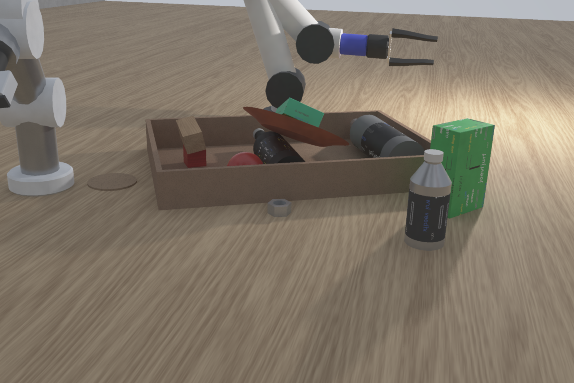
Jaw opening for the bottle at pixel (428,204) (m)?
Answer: The width across the bottle at pixel (428,204) works out to 0.065 meters.
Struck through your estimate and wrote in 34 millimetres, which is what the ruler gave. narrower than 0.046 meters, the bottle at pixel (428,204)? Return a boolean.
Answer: True
